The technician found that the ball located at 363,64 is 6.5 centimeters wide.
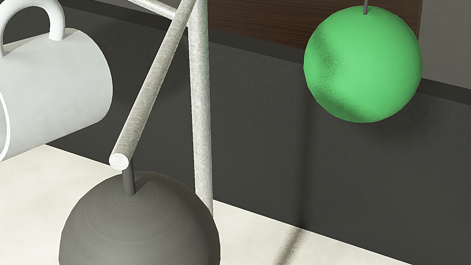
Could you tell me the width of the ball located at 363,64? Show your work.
Actual size = 6.5 cm (as stated)
There's nothing to calculate: the width is 6.5 cm.
